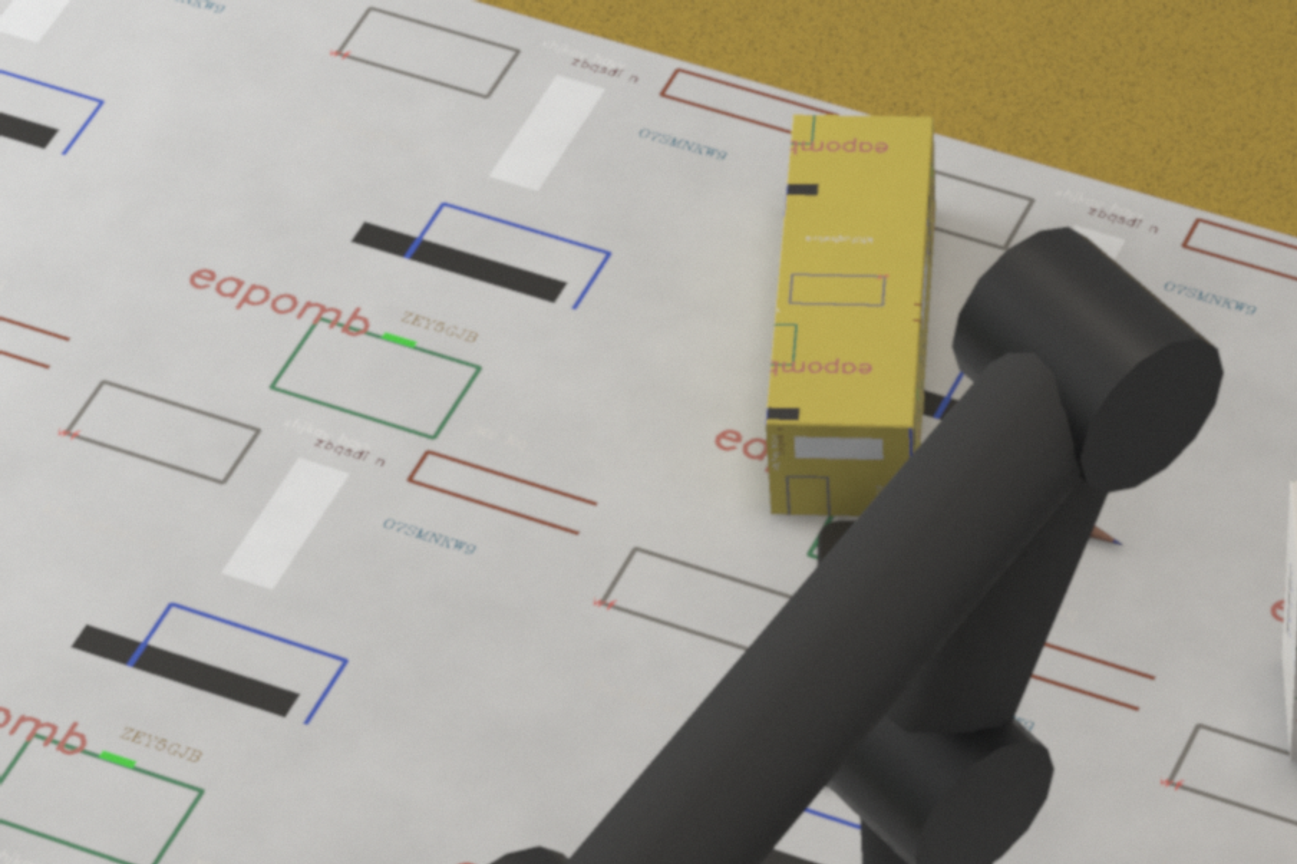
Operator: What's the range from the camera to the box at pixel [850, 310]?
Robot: Approx. 2.59 m
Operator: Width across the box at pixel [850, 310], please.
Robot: Approx. 0.07 m
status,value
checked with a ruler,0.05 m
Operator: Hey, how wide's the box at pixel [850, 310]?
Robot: 0.05 m
